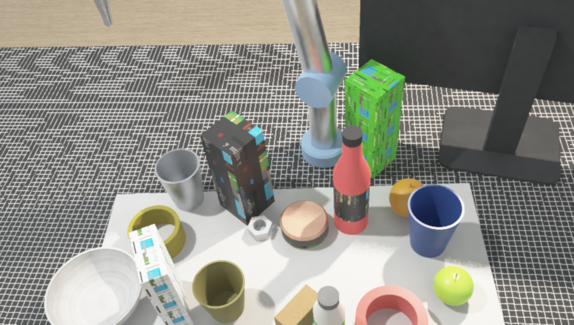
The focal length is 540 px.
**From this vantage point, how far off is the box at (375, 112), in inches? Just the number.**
35.3

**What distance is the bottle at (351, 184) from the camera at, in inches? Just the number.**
33.1

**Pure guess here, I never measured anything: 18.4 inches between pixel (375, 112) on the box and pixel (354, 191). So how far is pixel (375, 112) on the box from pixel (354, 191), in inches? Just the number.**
5.7

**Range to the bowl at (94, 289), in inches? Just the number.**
36

